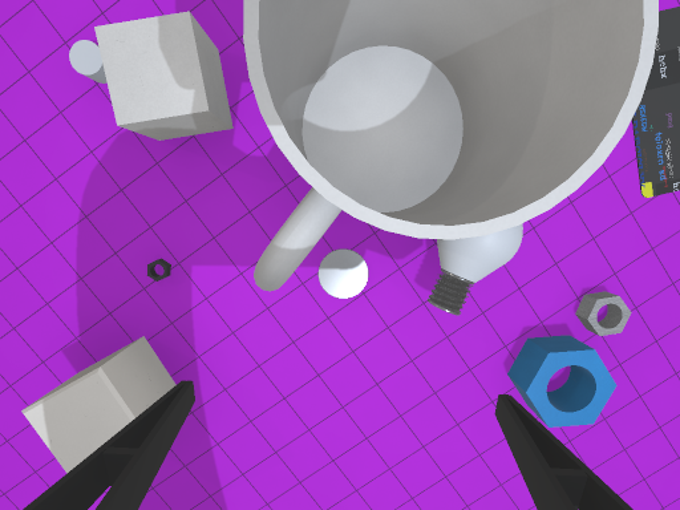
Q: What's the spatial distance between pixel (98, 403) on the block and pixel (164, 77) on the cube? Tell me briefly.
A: The distance is about 13.6 centimetres.
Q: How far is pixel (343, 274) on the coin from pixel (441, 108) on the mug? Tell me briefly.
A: I'd say 9.3 centimetres.
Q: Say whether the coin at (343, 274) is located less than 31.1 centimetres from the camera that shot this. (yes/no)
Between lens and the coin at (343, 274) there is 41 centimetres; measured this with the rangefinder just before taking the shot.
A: No.
